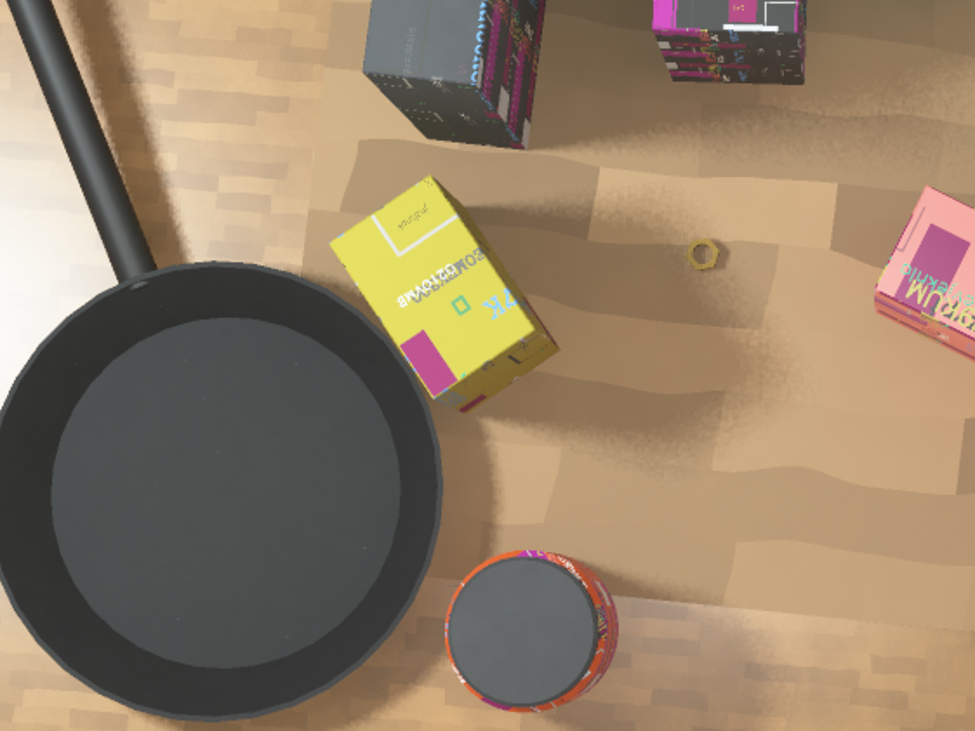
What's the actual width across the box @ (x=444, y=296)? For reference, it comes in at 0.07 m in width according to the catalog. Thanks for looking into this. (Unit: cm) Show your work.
Physical size = 7.0 cm (given)
No estimate is needed, so the answer is 7.0 cm.
